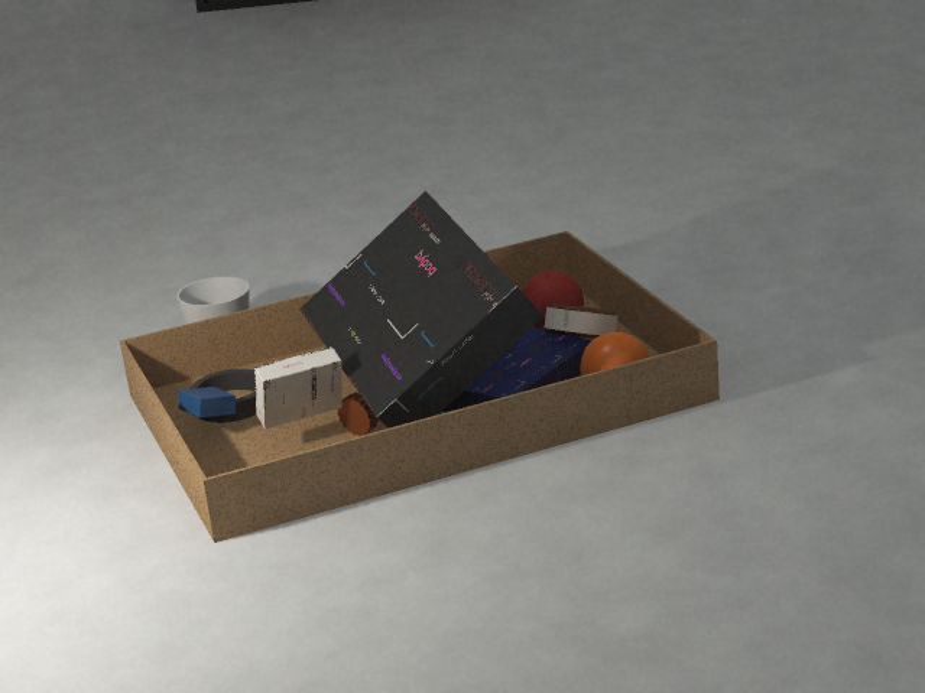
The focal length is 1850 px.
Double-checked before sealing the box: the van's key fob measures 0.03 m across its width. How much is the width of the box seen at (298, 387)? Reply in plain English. 0.1 m
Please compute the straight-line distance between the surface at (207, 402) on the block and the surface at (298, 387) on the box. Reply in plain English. It comes to 0.12 m.
